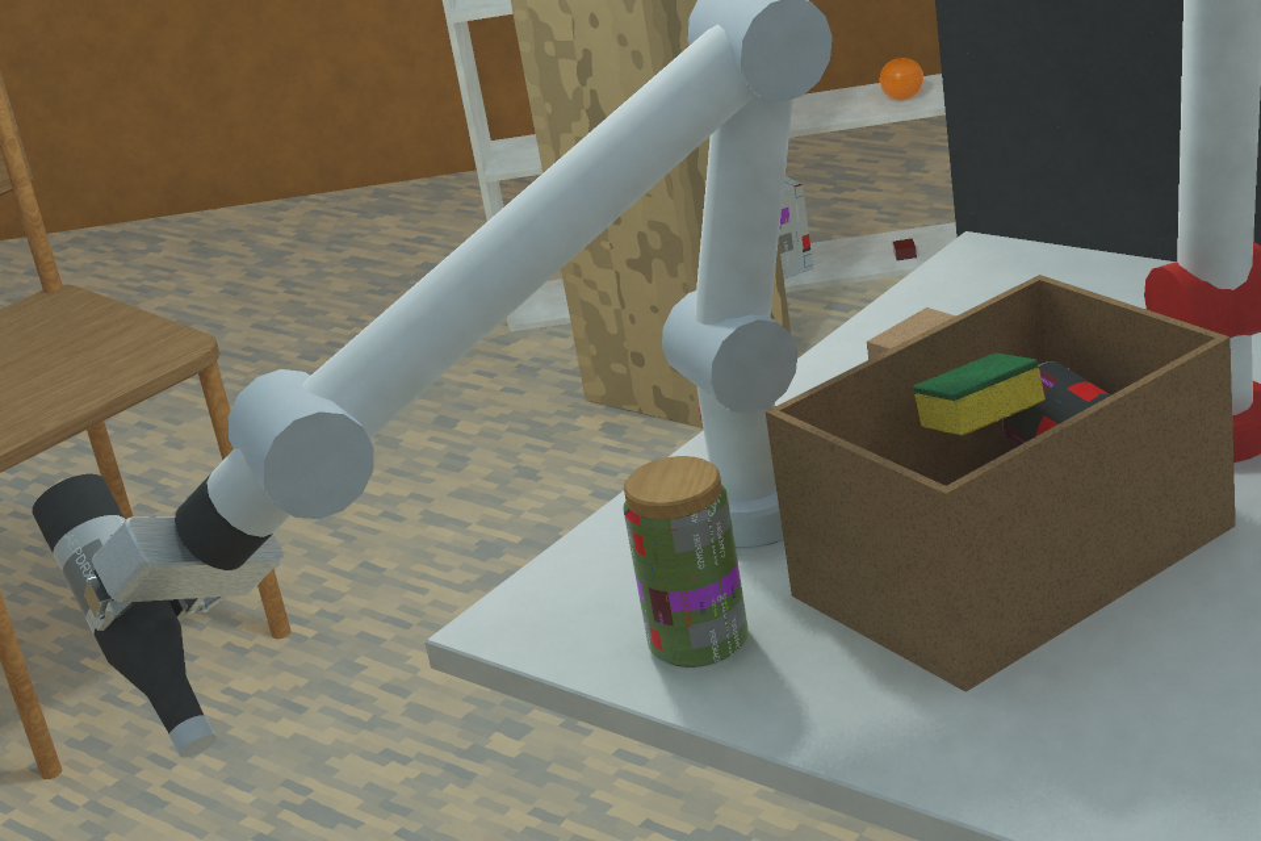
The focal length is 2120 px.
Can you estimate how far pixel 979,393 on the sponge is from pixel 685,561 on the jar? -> 27 centimeters.
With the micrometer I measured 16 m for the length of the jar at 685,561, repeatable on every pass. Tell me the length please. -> 16 m can't be right. It looks like about 16 centimeters.
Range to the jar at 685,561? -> 159 centimeters.
